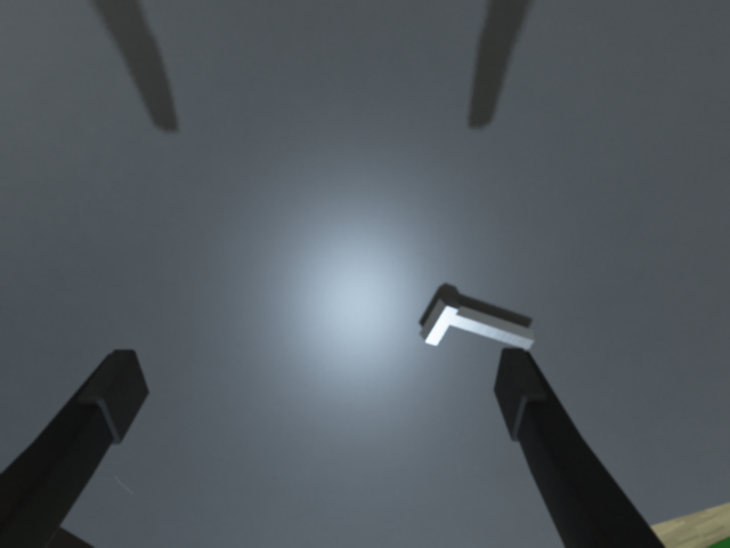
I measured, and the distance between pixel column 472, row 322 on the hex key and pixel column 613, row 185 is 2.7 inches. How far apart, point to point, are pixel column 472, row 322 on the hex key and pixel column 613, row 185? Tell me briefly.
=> Straight line: 2.7 inches.
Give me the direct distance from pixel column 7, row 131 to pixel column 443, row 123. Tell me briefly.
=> I get 5.4 inches.
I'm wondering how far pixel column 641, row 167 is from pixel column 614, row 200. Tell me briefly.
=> It comes to 0.5 inches.
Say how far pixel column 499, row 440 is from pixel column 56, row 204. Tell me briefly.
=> 8.4 inches
